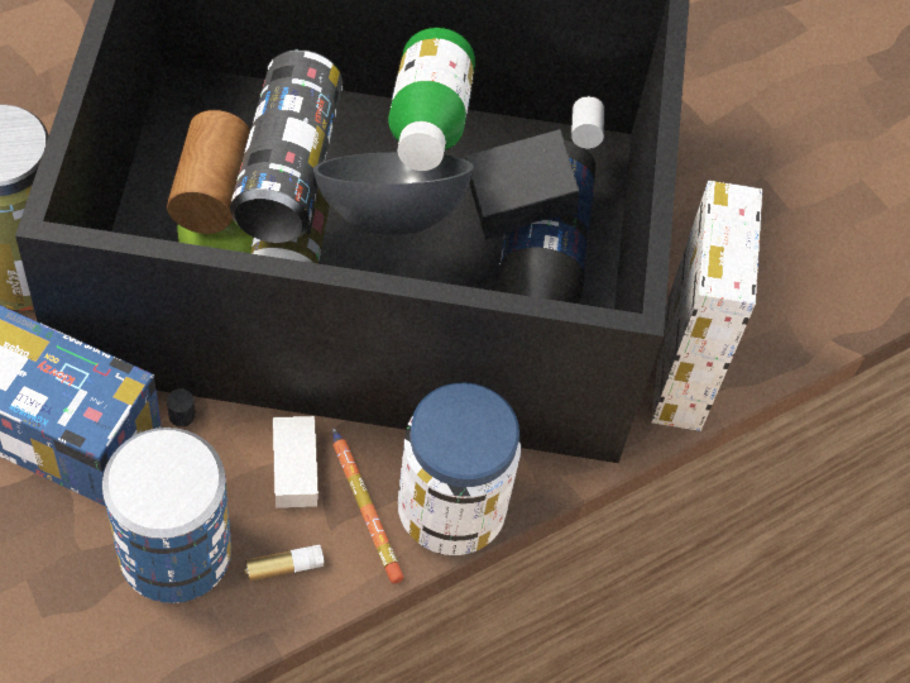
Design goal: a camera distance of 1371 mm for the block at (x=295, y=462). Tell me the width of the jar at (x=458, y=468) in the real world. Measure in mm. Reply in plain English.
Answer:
Around 71 mm across.
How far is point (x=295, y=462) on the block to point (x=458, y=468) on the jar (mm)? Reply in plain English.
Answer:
Just about 147 mm.
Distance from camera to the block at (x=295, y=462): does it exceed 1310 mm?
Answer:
no
